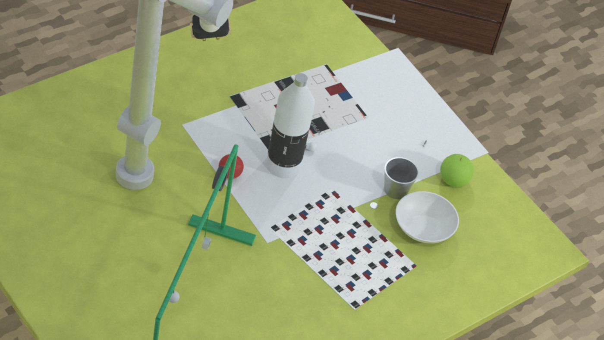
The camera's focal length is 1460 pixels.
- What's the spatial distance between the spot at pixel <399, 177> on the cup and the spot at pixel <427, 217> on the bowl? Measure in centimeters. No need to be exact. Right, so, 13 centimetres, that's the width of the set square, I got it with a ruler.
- ~13 centimetres.
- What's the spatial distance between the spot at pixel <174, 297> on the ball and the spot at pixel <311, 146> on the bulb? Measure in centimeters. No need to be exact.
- ~78 centimetres.
